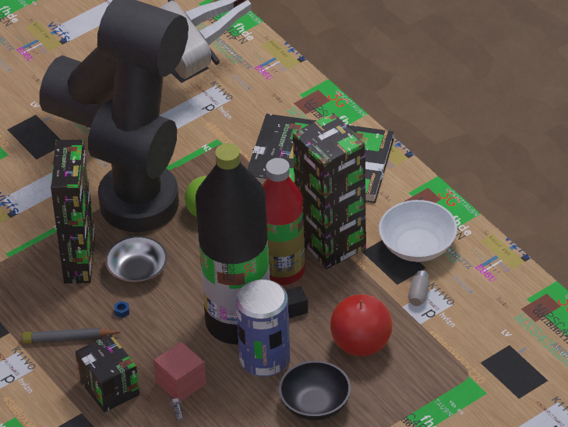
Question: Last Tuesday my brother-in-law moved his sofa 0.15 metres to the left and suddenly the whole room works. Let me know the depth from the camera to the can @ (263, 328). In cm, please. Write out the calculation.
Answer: Physical span ≈ 6.4 cm
Opposite edges: (238, 329), (288, 327)
Span in the image = √((288 − 238)² + (329 − 327)²) = 50 px
Focal length ≈ 2570 px
Distance from the camera = focal length × physical span / span in the image = 2570 × 6.4 / 50 = 329.0 cm
